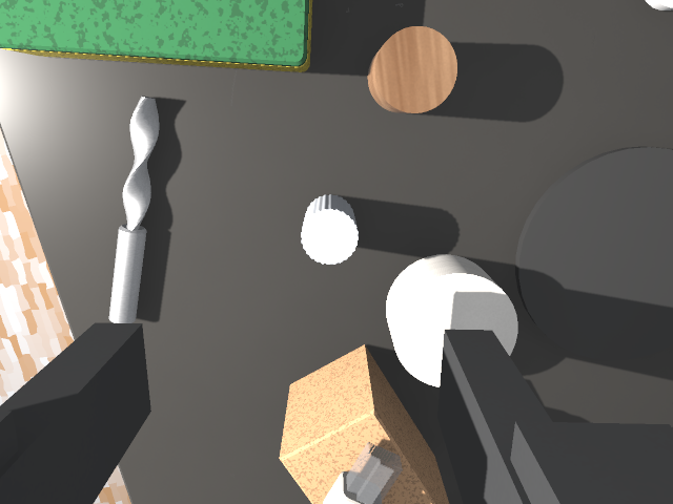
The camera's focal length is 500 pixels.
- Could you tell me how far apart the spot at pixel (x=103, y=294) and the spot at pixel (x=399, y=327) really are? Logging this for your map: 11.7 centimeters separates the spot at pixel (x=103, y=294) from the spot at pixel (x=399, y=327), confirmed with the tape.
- 11.7 centimeters
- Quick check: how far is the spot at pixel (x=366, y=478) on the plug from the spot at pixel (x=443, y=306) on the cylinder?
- Roughly 6.2 centimeters
